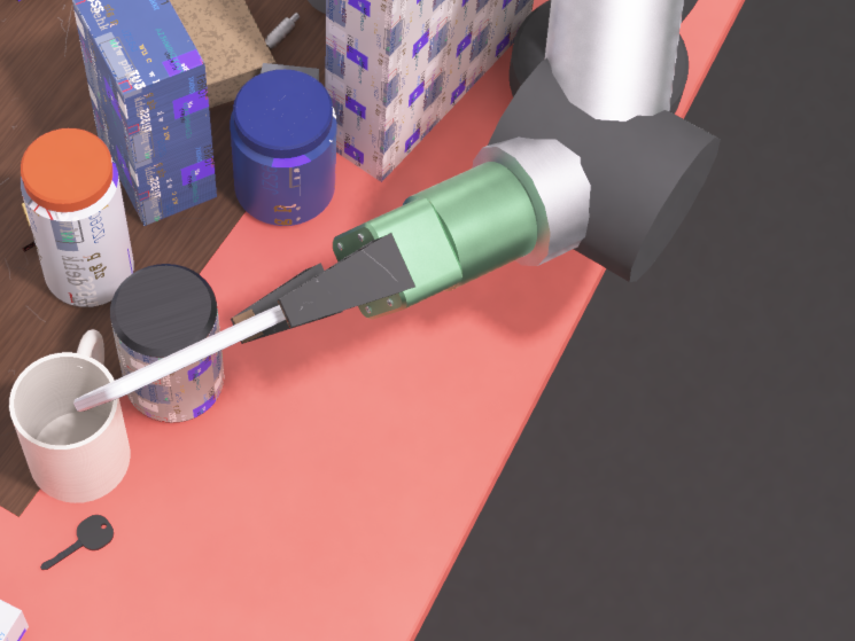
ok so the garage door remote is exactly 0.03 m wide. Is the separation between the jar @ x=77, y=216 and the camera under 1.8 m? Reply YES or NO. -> YES
